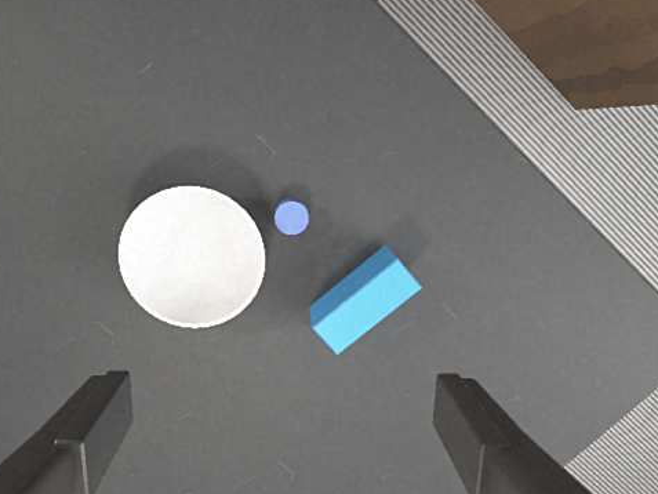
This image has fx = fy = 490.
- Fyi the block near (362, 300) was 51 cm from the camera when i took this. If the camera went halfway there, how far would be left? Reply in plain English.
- That comes to 25.5 cm.
